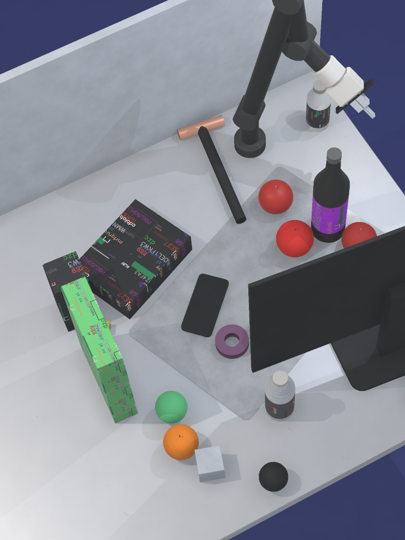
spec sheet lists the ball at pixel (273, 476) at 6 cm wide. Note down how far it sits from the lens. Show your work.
Real span = 6.0 cm, as given
Edges: (259, 476), (288, 476)
Span in pixels = 288 - 259 = 29 px
Focal length ≈ 1190 px
Distance from the camera = focal length × real span / span in pixels = 1190 × 6.0 / 29 = 246.2 cm
